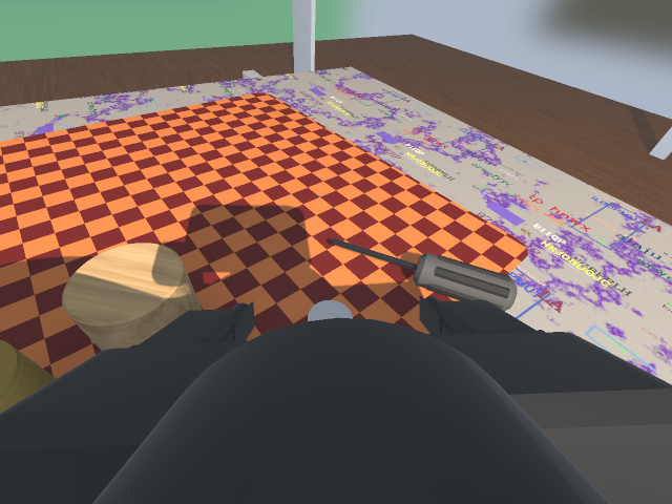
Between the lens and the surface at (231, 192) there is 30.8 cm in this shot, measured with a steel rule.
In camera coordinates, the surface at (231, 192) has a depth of 30.8 cm.
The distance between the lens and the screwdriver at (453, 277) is 21.5 cm.
